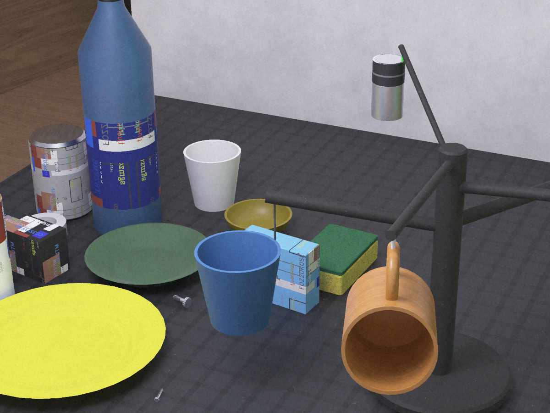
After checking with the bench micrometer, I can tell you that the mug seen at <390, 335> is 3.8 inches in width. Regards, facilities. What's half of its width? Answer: 1.9 inches.
